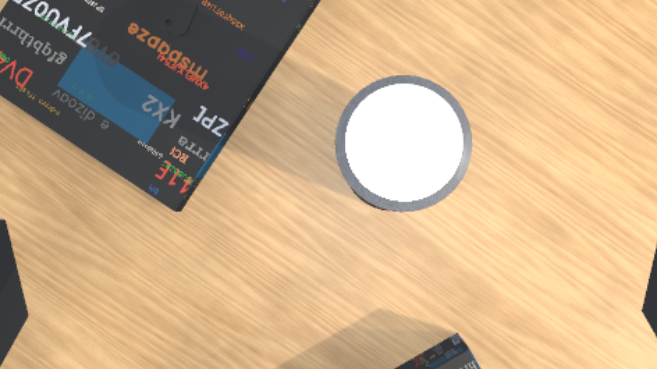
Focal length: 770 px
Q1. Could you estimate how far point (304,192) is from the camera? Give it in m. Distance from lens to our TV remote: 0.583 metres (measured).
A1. About 0.43 metres

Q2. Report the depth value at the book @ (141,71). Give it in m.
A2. About 0.42 metres

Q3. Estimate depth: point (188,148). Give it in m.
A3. About 0.418 metres

